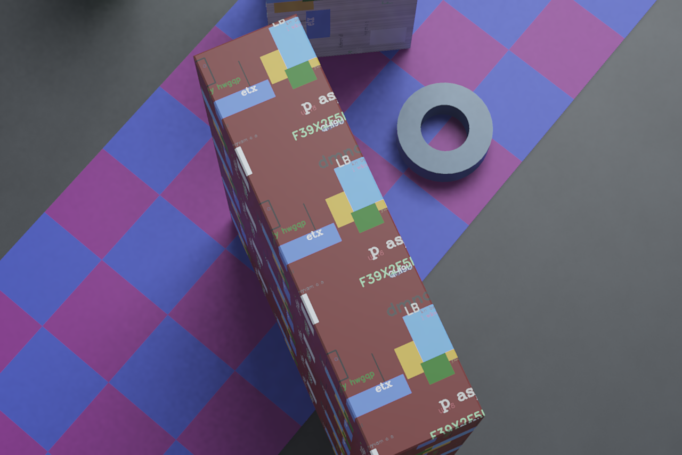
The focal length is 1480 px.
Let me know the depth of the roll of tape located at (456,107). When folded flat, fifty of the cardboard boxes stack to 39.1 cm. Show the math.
Real span ≈ 6.2 cm
Edge pixels: (398, 117), (488, 147)
Span in the image = √((488 - 398)² + (147 - 117)²) = 95 px
Depth = focal length · real span / span in the image = 1480 · 6.2 / 95 = 96.6 cm
